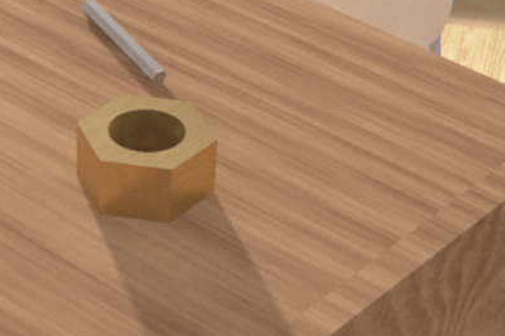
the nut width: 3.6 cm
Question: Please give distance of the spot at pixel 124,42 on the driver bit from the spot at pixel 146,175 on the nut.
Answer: 8.3 cm.

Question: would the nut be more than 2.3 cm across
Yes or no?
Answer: Yes.

